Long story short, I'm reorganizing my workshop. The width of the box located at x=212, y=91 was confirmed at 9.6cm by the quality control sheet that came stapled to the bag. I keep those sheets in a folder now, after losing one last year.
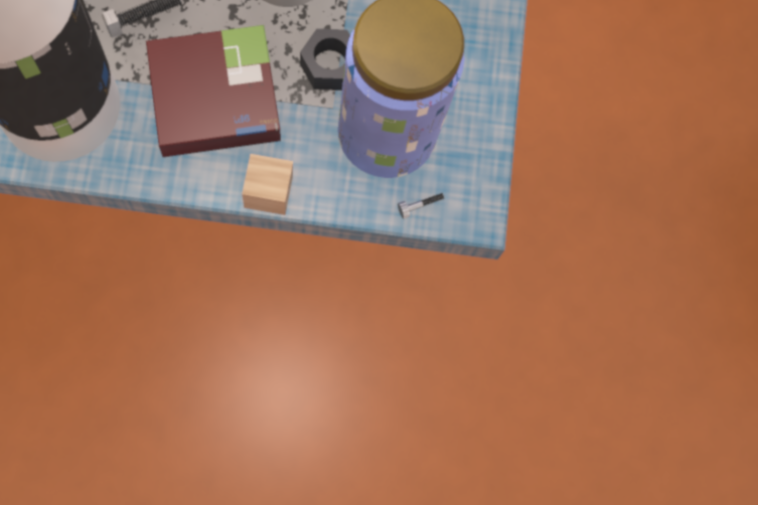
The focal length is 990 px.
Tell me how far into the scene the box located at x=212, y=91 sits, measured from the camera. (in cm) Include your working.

Actual span = 9.6 cm, as given
Edge pixels: (153, 99), (272, 83)
Apparent span = √((272 - 153)² + (99 - 83)²) = 120 px
Depth = focal length × actual span / apparent span = 990 × 9.6 / 120 = 79.2 cm
